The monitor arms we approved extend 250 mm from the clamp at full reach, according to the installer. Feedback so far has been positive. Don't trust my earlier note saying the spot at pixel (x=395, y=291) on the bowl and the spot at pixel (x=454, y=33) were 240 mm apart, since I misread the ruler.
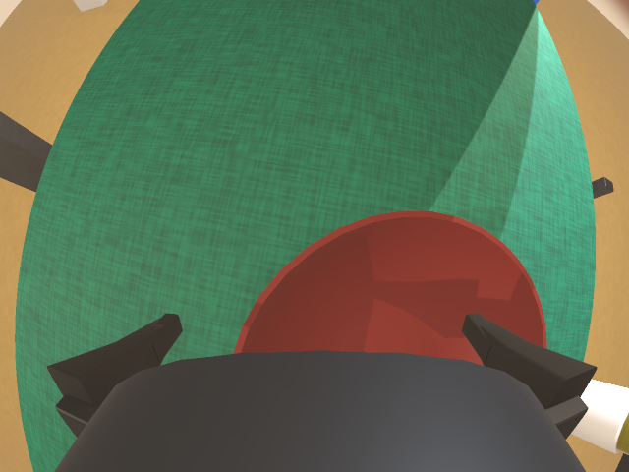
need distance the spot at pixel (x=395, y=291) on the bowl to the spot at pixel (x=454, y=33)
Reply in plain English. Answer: A string stretched from the spot at pixel (x=395, y=291) on the bowl to the spot at pixel (x=454, y=33) would measure 263 mm.
